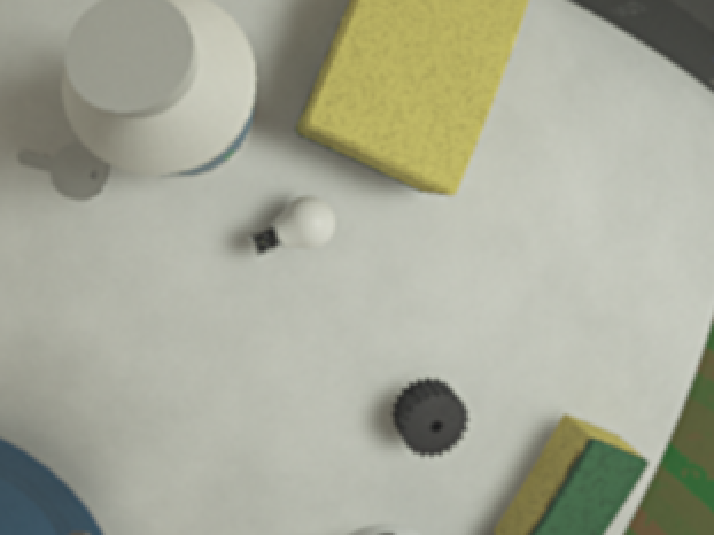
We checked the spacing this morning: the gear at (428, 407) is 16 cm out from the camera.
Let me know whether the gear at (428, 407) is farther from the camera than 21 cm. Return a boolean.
False

